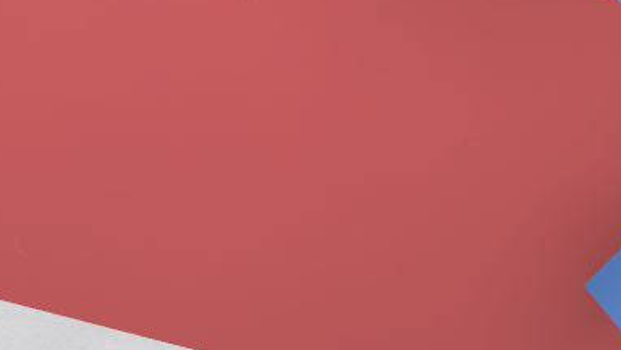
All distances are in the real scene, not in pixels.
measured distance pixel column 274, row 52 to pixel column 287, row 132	1.6 centimetres
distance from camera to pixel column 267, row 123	13.1 centimetres
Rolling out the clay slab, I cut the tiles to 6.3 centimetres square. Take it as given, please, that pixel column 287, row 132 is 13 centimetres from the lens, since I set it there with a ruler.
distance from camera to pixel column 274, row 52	12.1 centimetres
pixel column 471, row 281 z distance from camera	16.4 centimetres
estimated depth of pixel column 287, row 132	13 centimetres
